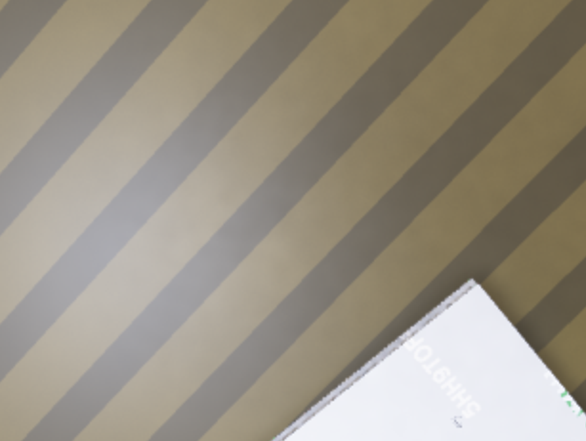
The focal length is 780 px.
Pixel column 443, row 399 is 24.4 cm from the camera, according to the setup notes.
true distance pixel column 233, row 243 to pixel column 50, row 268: 5.9 cm
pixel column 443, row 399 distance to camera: 24.4 cm
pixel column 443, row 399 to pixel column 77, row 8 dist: 16.5 cm
